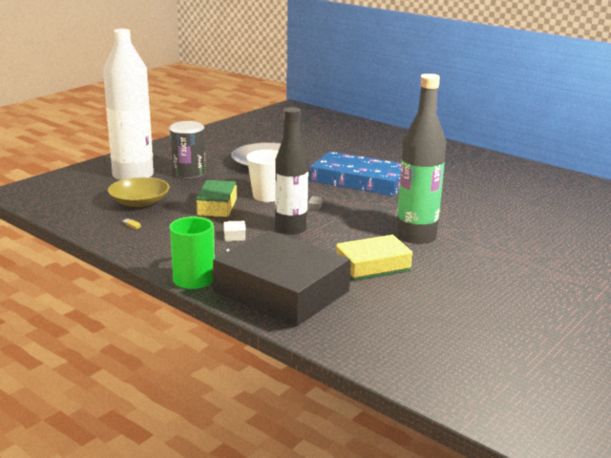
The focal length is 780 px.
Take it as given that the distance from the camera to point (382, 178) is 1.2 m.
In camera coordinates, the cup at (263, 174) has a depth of 1.15 m.
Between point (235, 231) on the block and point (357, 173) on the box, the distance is 0.26 m.
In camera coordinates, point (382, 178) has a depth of 1.2 m.
